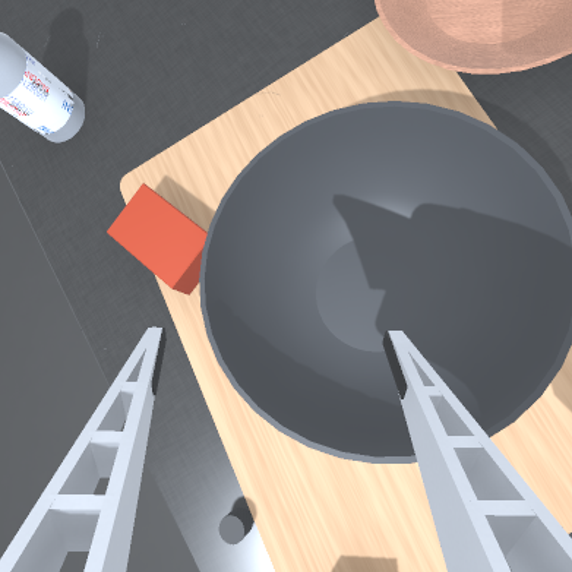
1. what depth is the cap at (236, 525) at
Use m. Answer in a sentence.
Measured from the camera, the cap at (236, 525) is 0.275 m away.
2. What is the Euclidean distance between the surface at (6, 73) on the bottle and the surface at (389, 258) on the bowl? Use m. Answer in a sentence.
A straight line from the surface at (6, 73) on the bottle to the surface at (389, 258) on the bowl would be 0.273 m long.
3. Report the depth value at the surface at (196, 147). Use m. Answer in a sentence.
The z-distance from the camera to the surface at (196, 147) is 0.343 m.
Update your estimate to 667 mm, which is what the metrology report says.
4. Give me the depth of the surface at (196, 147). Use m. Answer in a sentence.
The camera is separated from the surface at (196, 147) by 0.667 m.
